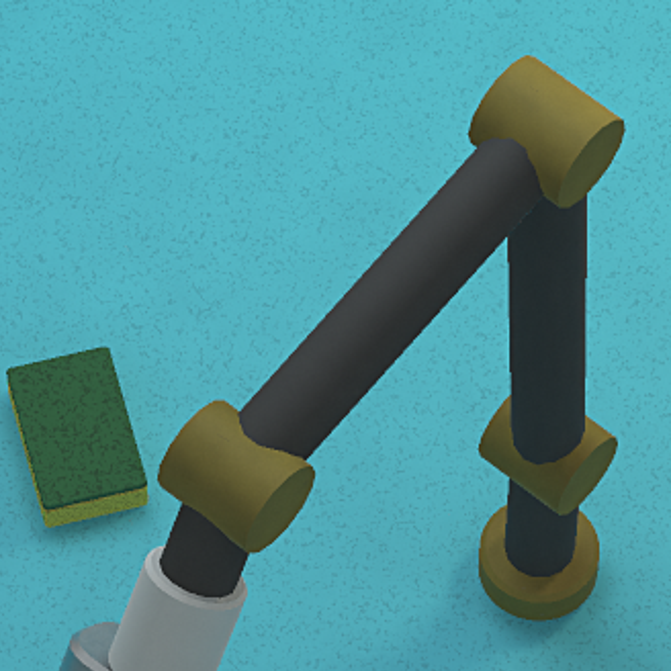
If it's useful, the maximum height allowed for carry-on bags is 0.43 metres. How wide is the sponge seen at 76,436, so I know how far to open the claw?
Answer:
~0.07 metres.
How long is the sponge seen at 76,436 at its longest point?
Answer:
~0.12 metres.
